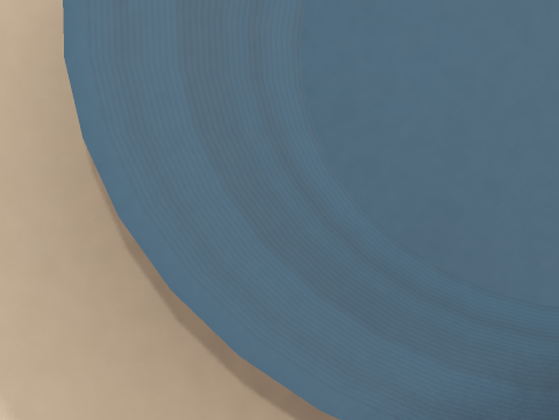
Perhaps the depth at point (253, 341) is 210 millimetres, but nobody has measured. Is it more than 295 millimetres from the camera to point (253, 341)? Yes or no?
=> Yes.
